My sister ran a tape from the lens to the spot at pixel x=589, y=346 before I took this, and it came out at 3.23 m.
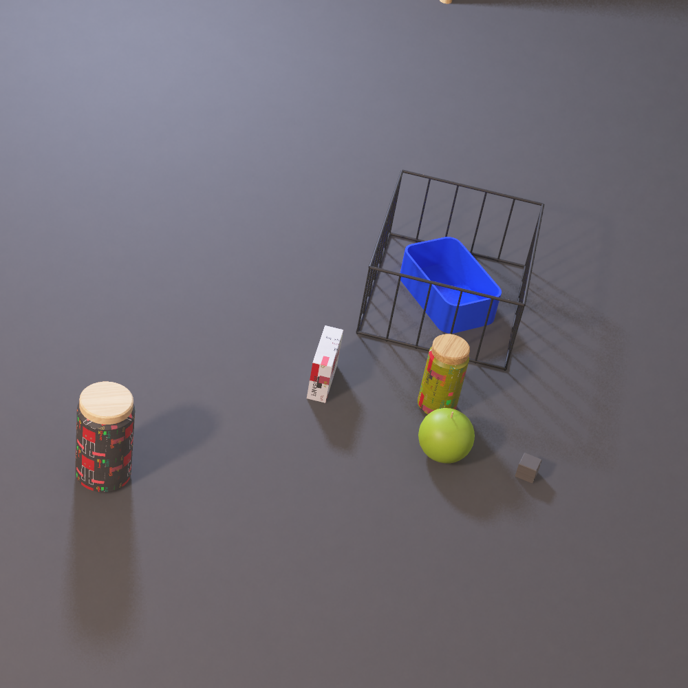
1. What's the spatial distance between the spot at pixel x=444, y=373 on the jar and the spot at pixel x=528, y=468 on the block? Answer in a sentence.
A straight line from the spot at pixel x=444, y=373 on the jar to the spot at pixel x=528, y=468 on the block would be 0.25 m long.
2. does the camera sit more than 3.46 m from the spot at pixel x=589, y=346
No.
